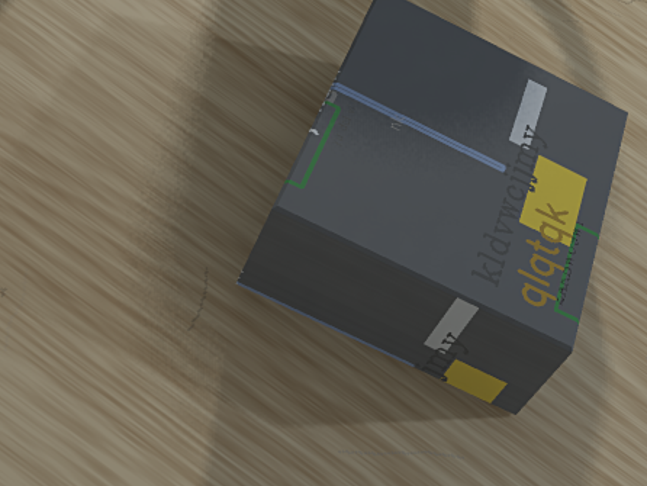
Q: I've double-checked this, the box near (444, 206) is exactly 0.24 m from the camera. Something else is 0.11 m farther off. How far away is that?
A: 0.35 m
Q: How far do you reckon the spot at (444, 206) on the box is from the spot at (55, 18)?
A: 0.092 m
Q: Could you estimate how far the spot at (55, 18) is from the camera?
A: 0.271 m
